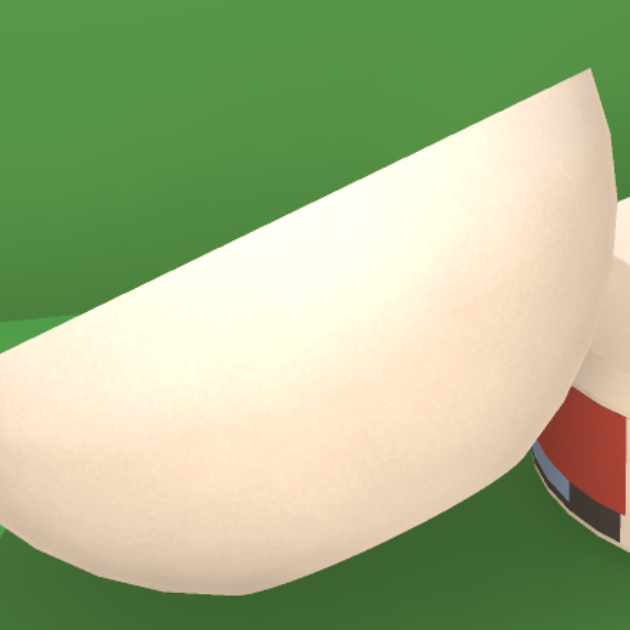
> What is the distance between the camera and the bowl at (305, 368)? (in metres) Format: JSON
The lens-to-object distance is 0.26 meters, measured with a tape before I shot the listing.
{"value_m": 0.26}
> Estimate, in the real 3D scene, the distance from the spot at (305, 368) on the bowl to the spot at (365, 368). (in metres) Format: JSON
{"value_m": 0.007}
